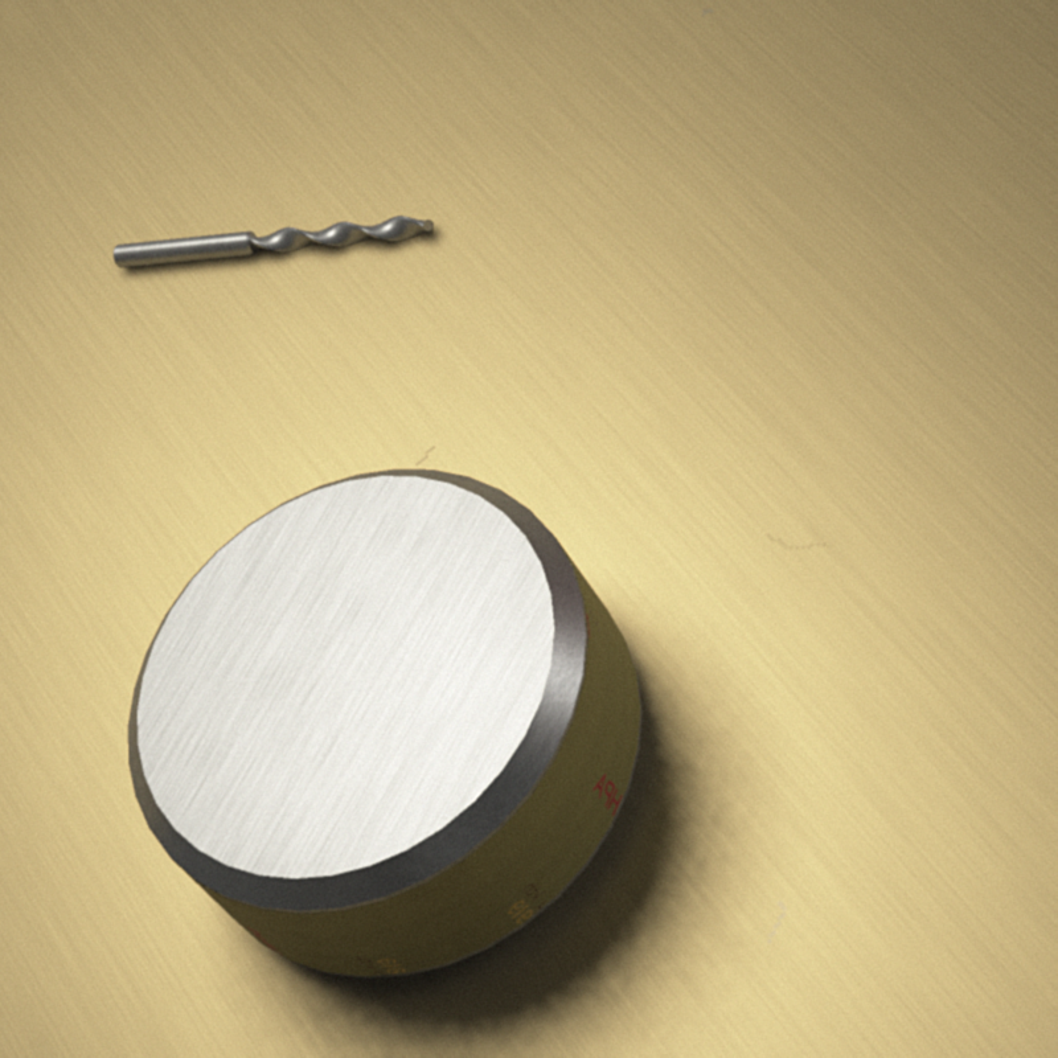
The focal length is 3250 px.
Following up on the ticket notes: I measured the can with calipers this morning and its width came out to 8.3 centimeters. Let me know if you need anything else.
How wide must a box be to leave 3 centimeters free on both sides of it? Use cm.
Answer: 14.3
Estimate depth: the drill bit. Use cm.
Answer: 65.6
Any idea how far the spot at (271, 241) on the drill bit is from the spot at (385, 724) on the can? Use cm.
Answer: 14.7
